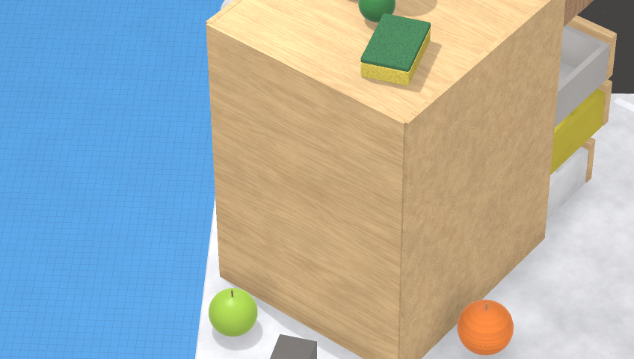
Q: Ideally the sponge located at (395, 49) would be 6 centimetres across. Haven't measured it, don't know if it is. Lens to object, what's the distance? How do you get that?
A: True span: about 6.2 cm
Opposite edges: (371, 37), (420, 61)
Apparent span = sqrt((420 - 371)^2 + (61 - 37)^2) = 55 px
Focal length: about 2170 px
Depth = focal length * true span / apparent span = 2170 * 6.2 / 55 = 244.6 cm
